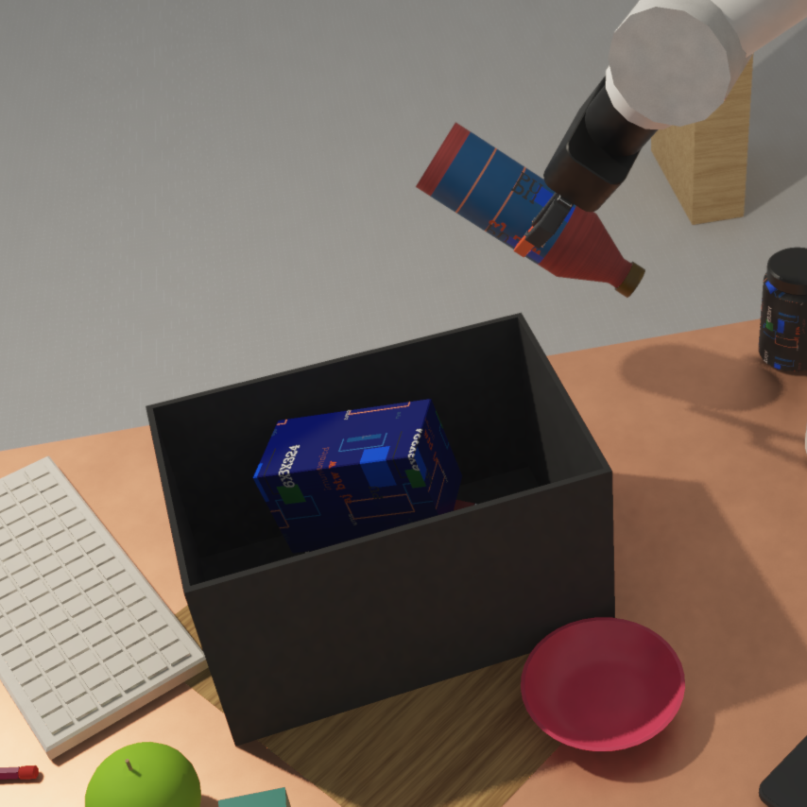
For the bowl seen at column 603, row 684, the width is 5 in.
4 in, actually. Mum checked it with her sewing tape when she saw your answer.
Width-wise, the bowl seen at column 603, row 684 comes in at 4 in.
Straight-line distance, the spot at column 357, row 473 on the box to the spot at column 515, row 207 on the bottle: 10 in.
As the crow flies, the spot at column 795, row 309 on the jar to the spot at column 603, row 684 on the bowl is 14 in.
